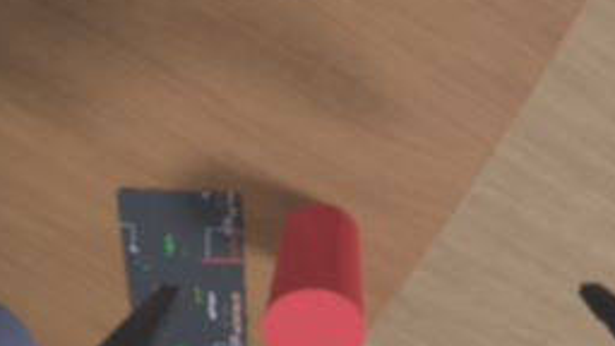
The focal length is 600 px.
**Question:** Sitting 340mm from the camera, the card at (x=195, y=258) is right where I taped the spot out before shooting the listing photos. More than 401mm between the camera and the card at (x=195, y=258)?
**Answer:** nope

